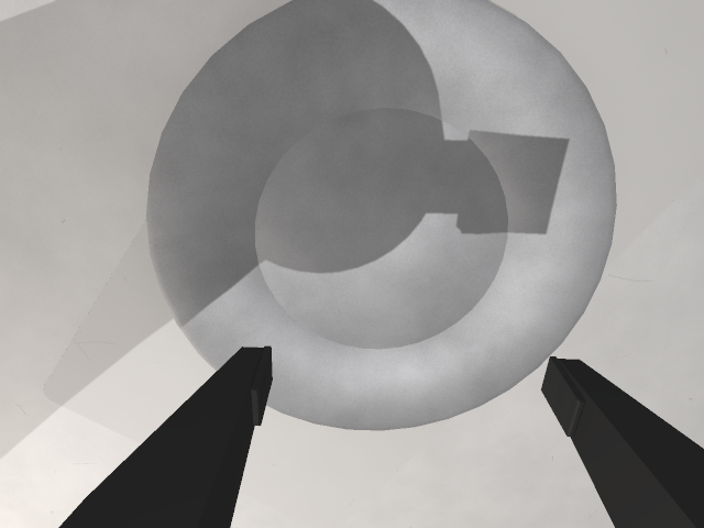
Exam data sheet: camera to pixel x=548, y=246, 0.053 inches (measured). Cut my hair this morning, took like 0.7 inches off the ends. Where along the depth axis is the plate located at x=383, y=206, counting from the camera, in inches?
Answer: 8.5 inches.
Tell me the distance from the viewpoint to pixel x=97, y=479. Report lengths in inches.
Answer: 11 inches.
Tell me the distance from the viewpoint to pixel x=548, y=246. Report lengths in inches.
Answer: That 0.053 inches doesn't fit this picture. I'd estimate 8.7 inches.
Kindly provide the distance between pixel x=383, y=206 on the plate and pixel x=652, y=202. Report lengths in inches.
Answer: 5.3 inches.
